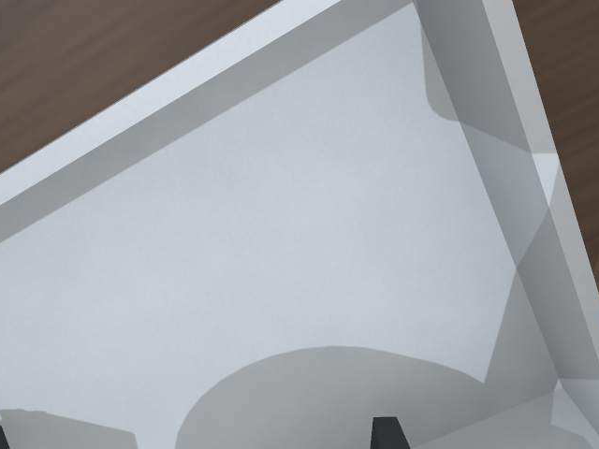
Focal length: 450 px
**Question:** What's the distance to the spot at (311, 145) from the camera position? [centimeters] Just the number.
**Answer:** 9.5

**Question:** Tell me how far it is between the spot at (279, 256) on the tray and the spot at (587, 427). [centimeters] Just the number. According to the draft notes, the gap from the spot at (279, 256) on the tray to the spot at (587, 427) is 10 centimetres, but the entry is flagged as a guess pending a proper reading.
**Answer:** 9.3

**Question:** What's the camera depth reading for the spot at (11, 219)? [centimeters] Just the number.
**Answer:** 9.8

